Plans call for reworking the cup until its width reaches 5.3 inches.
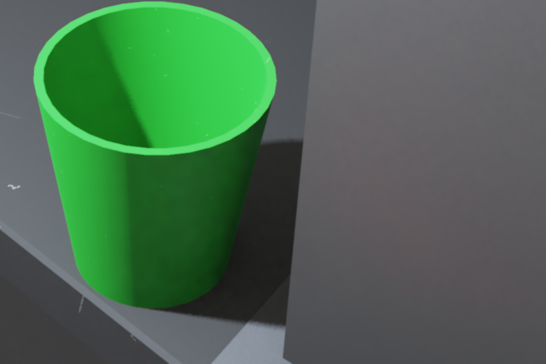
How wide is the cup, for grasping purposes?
2.9 inches.

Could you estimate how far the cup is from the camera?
24 inches.

